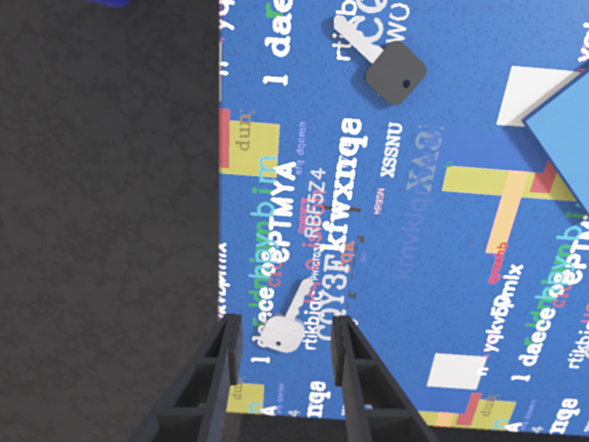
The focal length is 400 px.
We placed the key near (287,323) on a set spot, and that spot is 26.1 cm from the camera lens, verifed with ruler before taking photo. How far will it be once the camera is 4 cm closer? 22.1 cm
